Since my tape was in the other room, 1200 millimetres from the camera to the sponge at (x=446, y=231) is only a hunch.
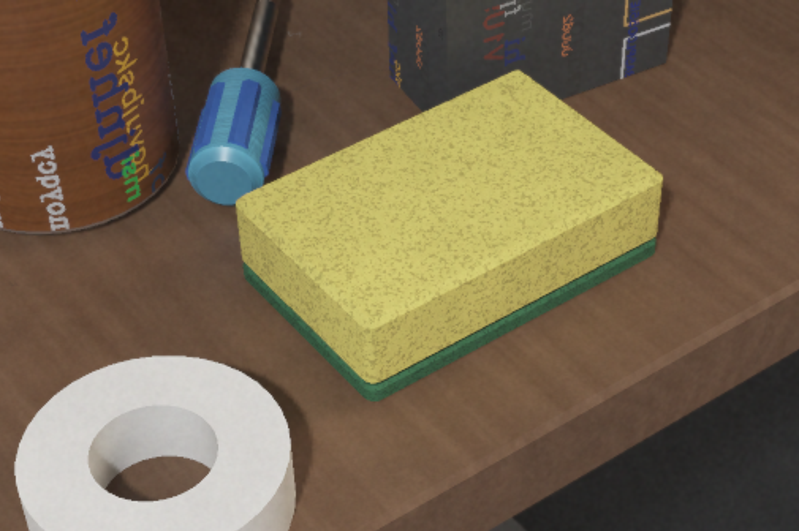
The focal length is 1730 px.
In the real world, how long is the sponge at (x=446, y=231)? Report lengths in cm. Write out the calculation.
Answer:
Distance ≈ 48.1 cm
Opposite edges: (281, 313), (611, 138)
Size in pixels = √((611 - 281)² + (313 - 138)²) = 374 px
Physical size = distance × size in pixels / focal length = 48.1 × 374 / 1730 = 10.4 cm
